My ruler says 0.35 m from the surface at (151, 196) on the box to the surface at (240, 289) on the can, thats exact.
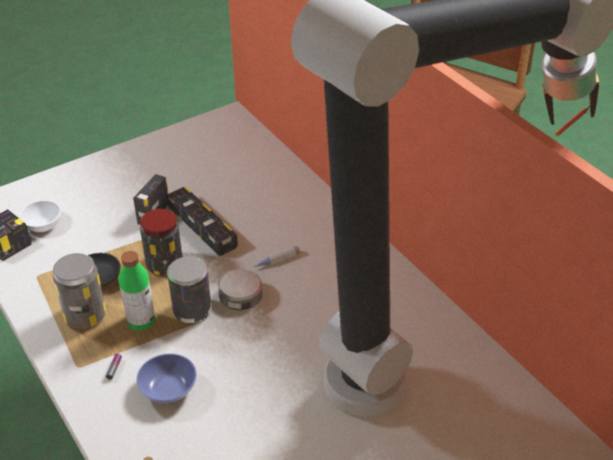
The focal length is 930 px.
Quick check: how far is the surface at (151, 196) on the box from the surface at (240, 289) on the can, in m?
0.35 m.
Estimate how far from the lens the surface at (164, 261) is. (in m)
2.02 m.
